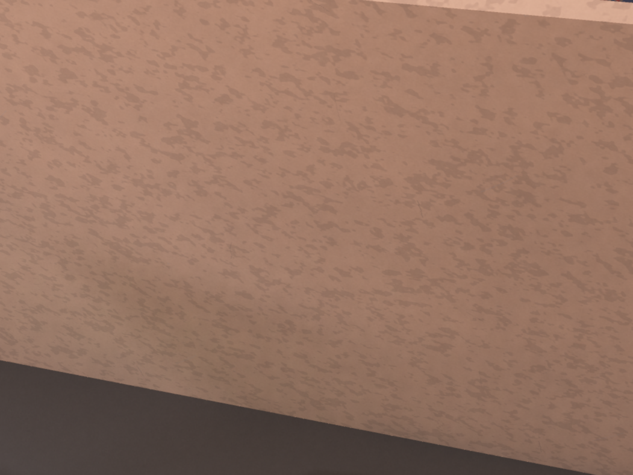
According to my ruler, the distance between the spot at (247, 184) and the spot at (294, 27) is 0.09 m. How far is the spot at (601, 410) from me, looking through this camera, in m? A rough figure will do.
0.6 m

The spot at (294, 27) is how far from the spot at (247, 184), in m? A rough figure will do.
0.09 m

